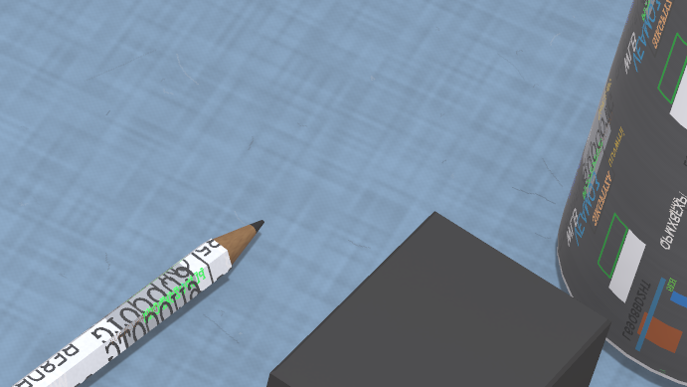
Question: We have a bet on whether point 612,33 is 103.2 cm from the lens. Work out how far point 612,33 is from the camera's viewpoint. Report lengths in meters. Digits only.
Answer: 0.897

